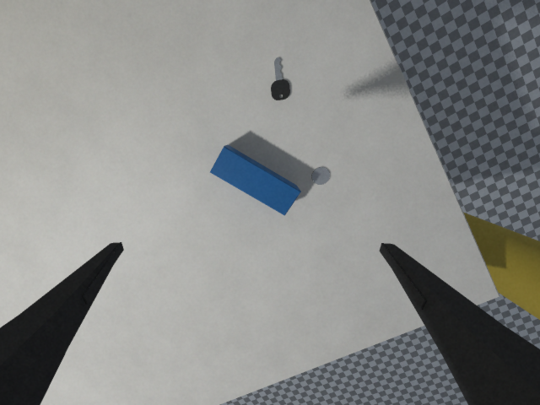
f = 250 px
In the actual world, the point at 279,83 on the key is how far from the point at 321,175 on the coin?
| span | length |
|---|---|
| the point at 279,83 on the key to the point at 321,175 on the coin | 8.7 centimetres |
8.7 centimetres
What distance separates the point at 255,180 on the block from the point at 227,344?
19.9 centimetres
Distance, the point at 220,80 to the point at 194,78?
2.3 centimetres
